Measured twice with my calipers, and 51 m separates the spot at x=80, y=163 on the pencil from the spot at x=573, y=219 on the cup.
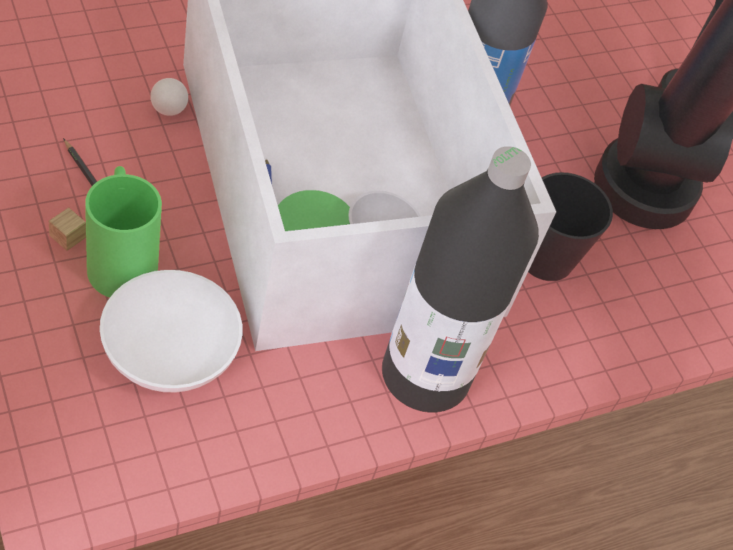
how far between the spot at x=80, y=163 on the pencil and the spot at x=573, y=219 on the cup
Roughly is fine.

About 51 centimetres, going by the photo. Is 51 m a typo?

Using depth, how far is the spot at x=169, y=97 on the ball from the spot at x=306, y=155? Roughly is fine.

16 centimetres.

